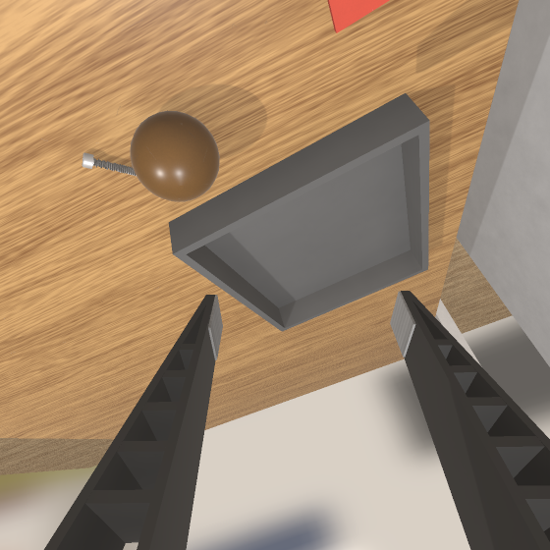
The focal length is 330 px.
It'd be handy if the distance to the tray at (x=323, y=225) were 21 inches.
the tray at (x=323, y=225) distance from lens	14 inches.
